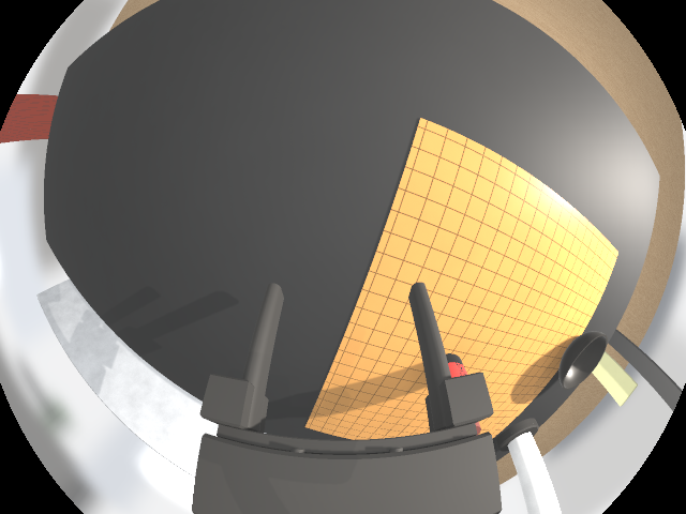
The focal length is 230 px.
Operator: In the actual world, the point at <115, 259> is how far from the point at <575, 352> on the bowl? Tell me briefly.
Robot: Just about 70.5 centimeters.
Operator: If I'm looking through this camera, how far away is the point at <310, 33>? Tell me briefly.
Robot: The point at <310, 33> sits about 14.1 centimeters away.
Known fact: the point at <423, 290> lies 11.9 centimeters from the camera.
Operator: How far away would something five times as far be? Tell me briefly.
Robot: It works out to 59.5 centimeters.
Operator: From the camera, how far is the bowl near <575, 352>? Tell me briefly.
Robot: 16.2 centimeters from the camera.
